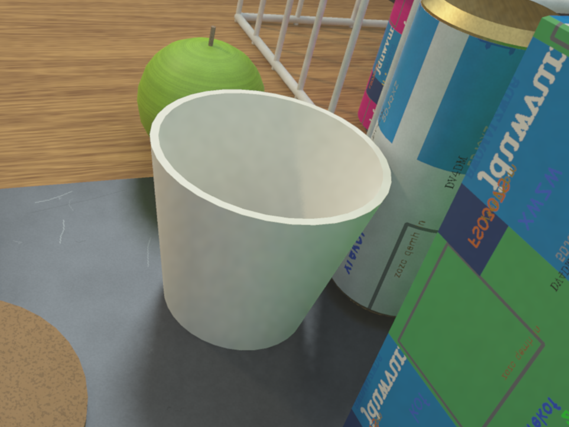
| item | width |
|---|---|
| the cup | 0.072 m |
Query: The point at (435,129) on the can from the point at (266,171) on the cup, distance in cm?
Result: 7.2 cm
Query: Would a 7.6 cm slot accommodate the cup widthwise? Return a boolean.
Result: true
